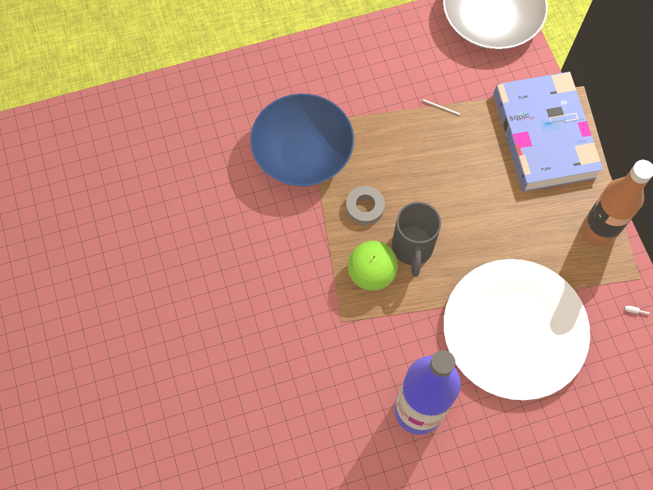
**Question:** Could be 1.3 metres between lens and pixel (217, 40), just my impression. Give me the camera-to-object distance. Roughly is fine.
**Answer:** 2.4 metres

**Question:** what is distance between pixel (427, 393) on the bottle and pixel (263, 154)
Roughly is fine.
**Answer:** 0.5 metres

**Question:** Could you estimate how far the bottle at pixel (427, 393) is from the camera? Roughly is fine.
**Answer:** 1.3 metres

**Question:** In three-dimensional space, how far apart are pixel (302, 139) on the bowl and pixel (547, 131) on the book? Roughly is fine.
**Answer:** 0.4 metres

